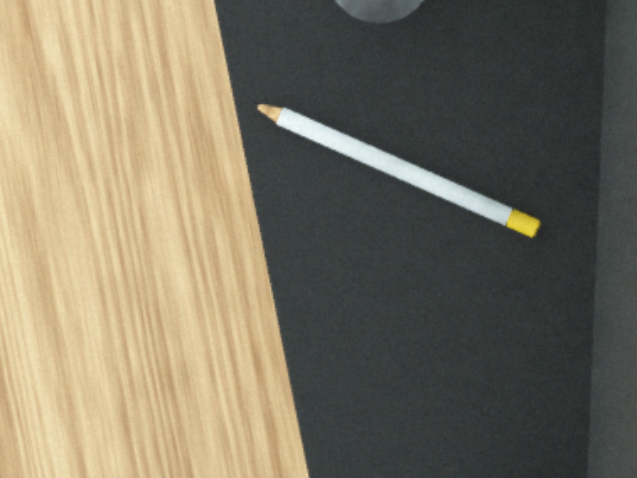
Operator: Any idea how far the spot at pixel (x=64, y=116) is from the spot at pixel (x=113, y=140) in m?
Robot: 0.05 metres or so.
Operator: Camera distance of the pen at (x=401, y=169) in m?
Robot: It's 0.83 metres away.
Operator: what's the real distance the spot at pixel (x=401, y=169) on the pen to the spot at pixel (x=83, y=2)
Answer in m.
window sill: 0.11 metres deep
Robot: I get 0.96 metres.
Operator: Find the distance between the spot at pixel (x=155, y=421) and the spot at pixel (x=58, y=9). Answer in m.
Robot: approx 0.42 metres
